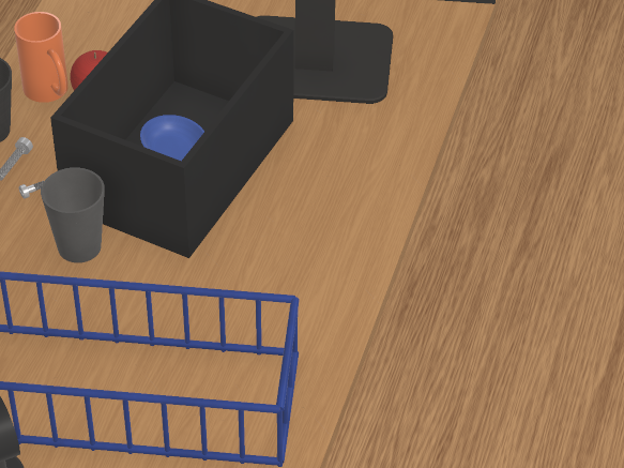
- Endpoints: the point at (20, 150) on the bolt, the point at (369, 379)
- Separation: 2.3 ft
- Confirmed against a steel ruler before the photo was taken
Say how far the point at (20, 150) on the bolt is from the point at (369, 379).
Straight line: 2.3 ft.
